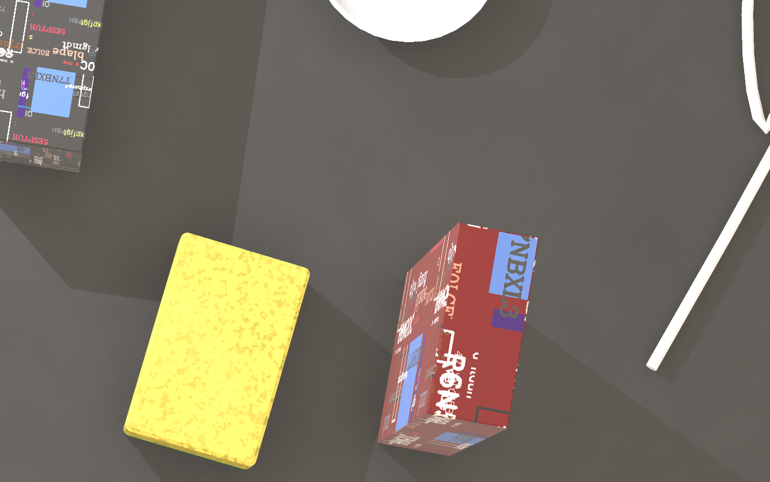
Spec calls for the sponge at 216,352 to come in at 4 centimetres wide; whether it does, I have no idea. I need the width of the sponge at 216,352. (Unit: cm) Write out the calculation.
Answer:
Depth ≈ 158.0 cm
Edges: (151, 332), (281, 370)
Size in the image = √((281 − 151)² + (370 − 332)²) = 135 px
Focal length ≈ 2950 px
Actual size = depth × size in the image / focal length = 158.0 × 135 / 2950 = 7.2 cm
